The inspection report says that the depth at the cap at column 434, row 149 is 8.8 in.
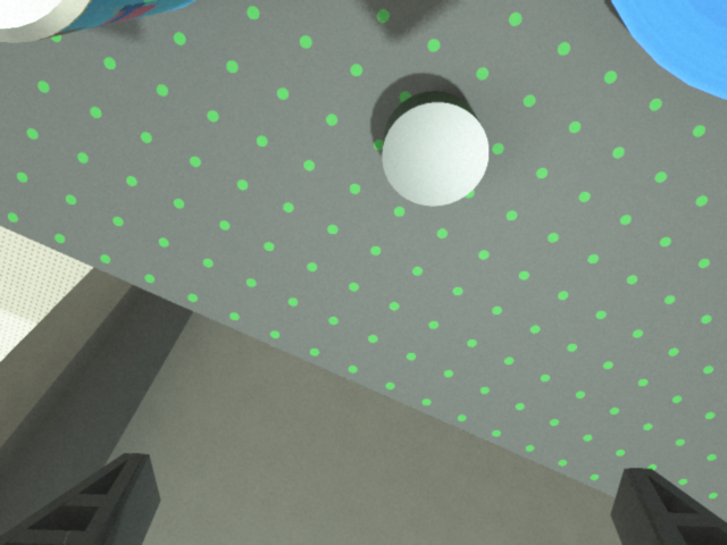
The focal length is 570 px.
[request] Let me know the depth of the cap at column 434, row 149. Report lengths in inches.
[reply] 8.8 in
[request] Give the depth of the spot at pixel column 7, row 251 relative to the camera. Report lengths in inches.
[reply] around 36 in
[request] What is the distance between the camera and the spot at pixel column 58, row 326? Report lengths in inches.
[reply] around 25.3 in
